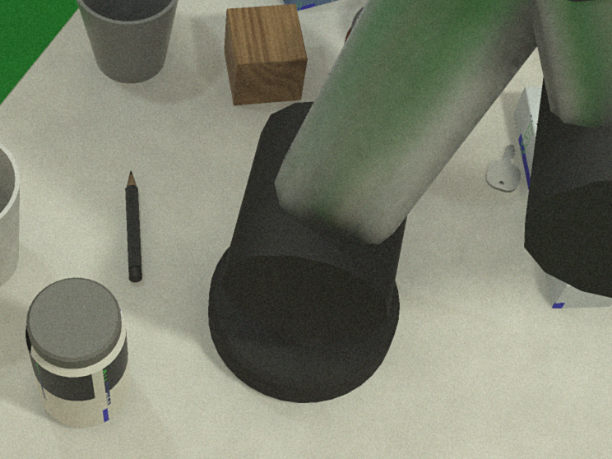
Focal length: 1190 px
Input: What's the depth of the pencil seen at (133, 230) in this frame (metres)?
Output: The pencil seen at (133, 230) sits about 0.9 meters away.
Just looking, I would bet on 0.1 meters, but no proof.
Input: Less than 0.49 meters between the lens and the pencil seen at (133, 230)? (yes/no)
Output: no
